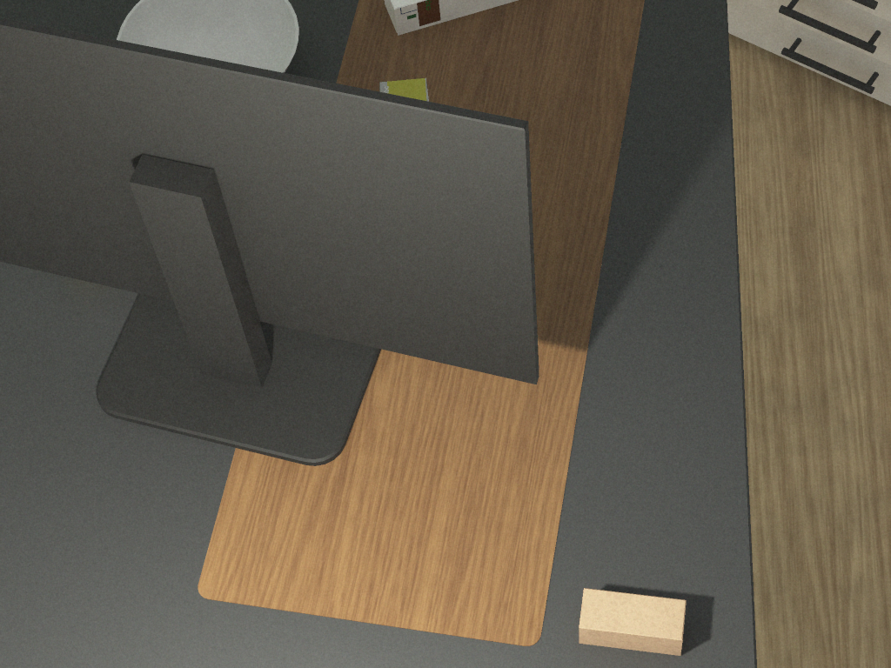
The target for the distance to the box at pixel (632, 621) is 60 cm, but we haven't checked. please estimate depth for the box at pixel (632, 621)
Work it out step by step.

True span: about 7.6 cm
Opposite edges: (581, 615), (683, 627)
Apparent span = sqrt((683 - 581)^2 + (627 - 615)^2) = 103 px
Focal length: about 1720 px
Depth = focal length * true span / apparent span = 1720 * 7.6 / 103 = 126.9 cm
